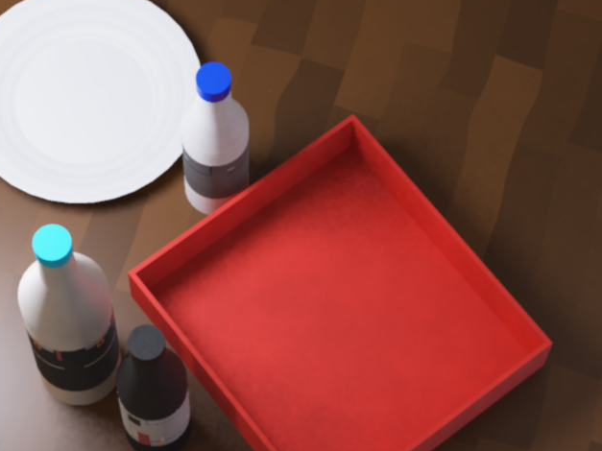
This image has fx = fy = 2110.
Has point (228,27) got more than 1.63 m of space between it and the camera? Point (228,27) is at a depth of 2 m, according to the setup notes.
yes
